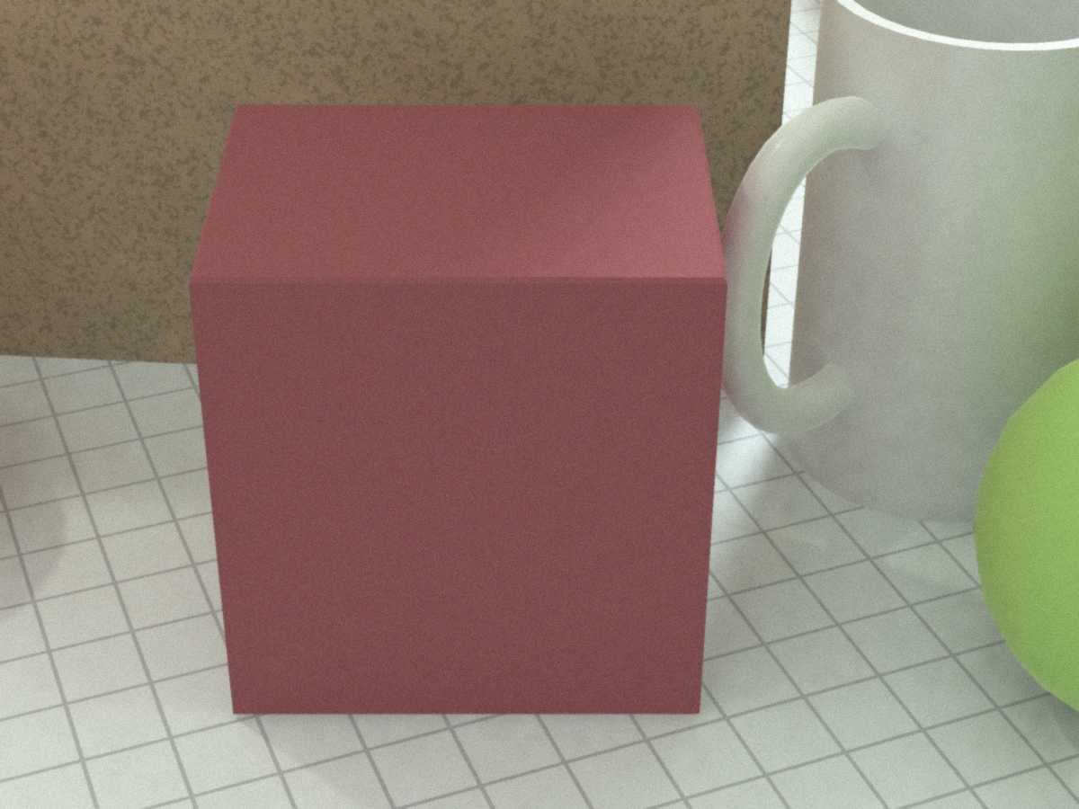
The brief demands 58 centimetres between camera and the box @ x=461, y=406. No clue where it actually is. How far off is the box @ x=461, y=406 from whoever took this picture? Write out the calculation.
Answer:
True span ≈ 8.9 cm
Edges: (201, 409), (718, 409)
Span in pixels = 718 - 201 = 517 px
Focal length ≈ 2050 px
Distance from the camera = focal length × true span / span in pixels = 2050 × 8.9 / 517 = 35.3 cm
